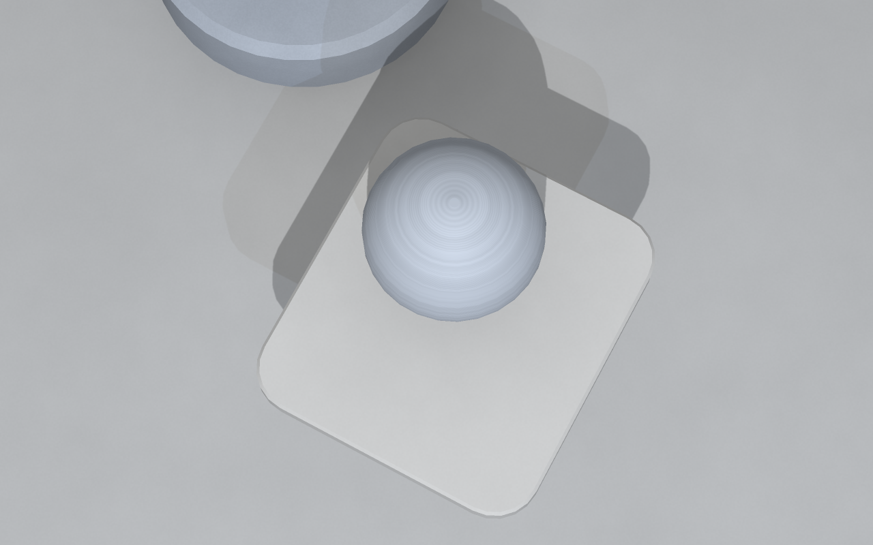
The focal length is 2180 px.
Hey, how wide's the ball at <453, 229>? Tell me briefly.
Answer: In reality, the ball at <453, 229> is 0.055 m wide.
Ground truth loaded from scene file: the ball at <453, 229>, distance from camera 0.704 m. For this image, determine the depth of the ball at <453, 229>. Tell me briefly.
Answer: The depth of the ball at <453, 229> is 0.704 m.
